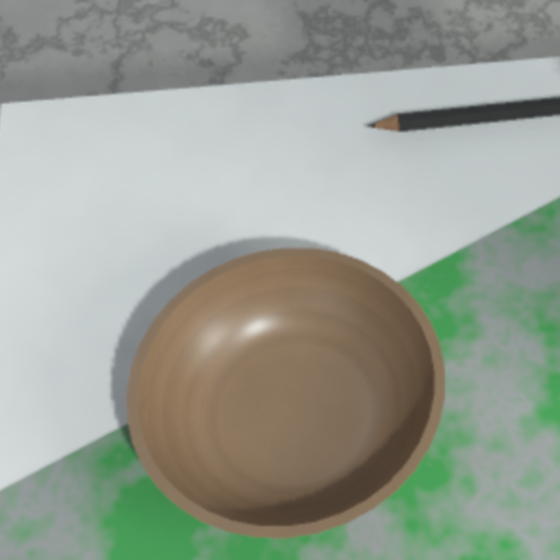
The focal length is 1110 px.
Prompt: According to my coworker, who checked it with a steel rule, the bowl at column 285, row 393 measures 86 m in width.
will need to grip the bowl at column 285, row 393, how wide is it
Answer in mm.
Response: That 86 m doesn't fit this picture. I'd estimate 86 millimetres.

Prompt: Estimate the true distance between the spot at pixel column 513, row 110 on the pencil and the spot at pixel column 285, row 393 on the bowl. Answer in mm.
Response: Somewhere around 127 millimetres.

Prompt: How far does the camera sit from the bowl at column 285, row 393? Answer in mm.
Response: That's 324 millimetres.

